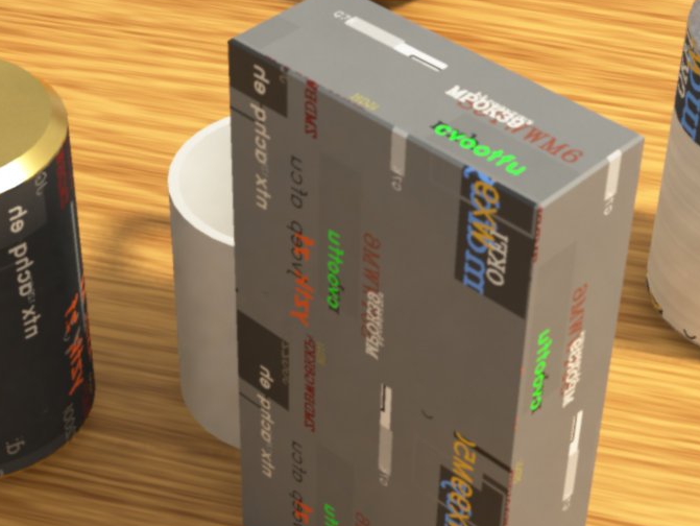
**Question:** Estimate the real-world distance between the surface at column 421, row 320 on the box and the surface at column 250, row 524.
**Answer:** 0.129 metres

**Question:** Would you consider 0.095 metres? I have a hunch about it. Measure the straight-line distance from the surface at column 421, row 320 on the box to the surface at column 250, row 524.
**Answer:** 0.129 metres

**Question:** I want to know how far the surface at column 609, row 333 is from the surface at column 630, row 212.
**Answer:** 0.035 metres

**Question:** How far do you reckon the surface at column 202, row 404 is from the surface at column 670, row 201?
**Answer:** 0.161 metres

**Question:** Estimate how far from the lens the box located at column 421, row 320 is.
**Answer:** 0.393 metres

